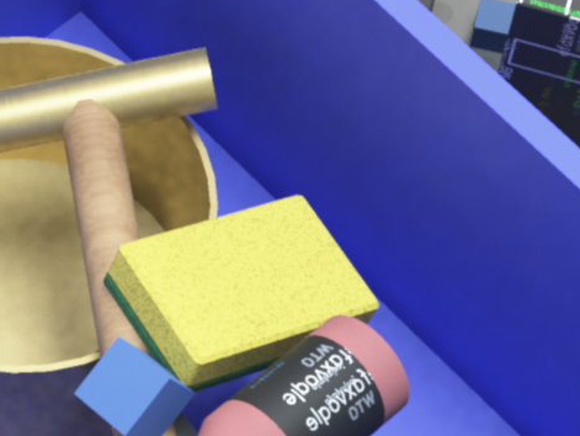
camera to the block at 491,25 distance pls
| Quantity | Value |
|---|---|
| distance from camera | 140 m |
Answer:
140 m can't be right. It looks like about 140.5cm.
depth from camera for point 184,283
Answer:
~116.3cm
